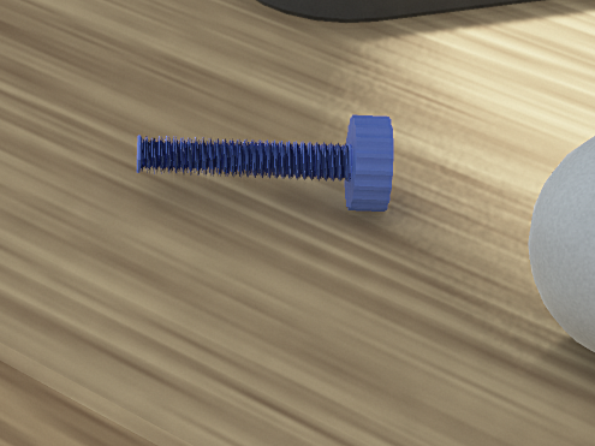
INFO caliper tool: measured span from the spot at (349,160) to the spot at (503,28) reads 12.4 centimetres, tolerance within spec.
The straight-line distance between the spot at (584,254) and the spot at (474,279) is 5.6 centimetres.
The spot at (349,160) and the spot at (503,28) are 12.4 centimetres apart.
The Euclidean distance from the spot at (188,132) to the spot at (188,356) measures 10.3 centimetres.
